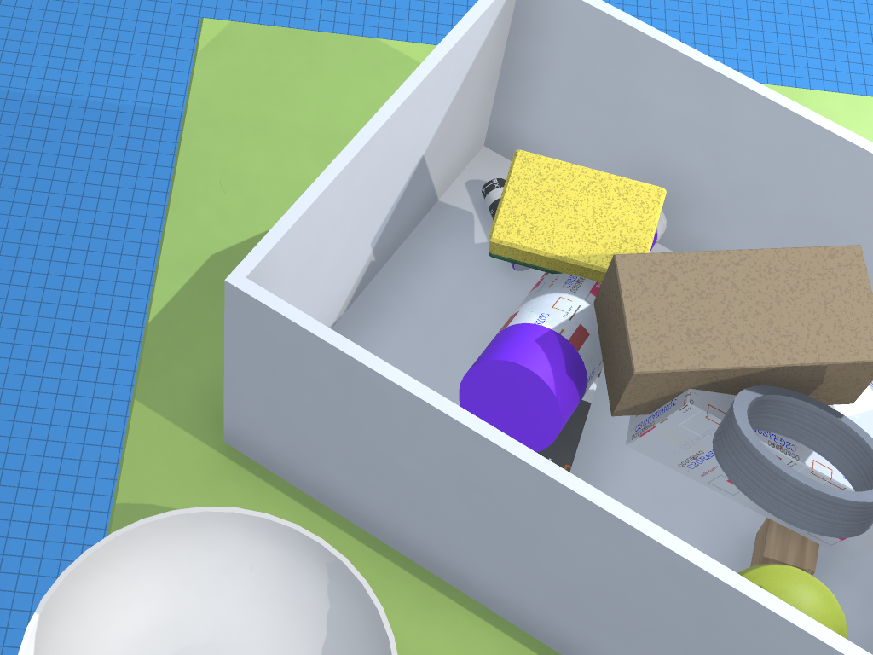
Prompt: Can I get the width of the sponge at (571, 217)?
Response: 6.3 cm

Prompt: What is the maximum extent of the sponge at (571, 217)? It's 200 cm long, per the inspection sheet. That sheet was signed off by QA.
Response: It looks closer to 9 cm, so I'd double-check that 200 cm.

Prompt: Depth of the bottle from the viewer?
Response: 83.1 cm

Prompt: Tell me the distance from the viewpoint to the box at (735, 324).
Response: 82.2 cm

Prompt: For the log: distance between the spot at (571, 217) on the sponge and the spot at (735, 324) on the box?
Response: 12.1 cm

